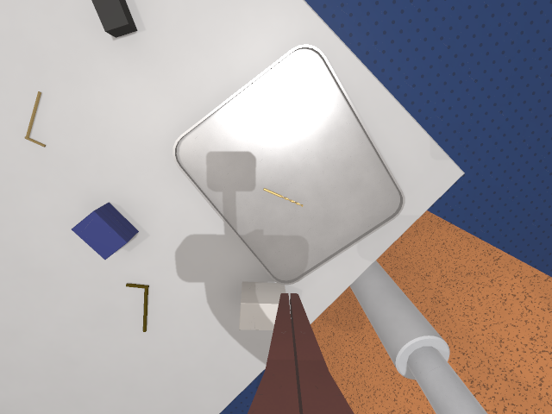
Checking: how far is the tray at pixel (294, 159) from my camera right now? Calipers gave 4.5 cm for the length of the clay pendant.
about 35.1 cm
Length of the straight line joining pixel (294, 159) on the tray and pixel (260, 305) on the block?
about 19.1 cm
